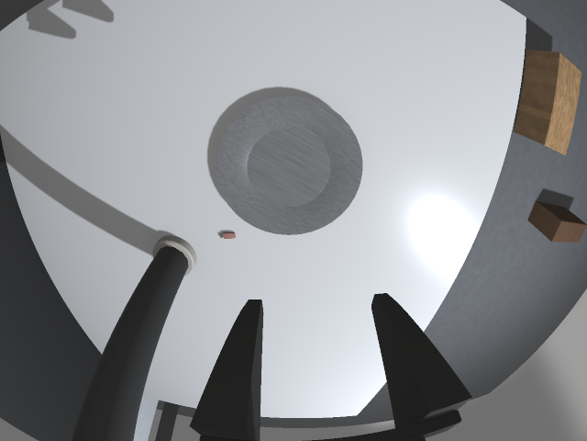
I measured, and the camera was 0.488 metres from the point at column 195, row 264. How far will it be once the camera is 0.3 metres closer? It works out to 0.188 metres.
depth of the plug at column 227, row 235 0.447 metres from the camera.
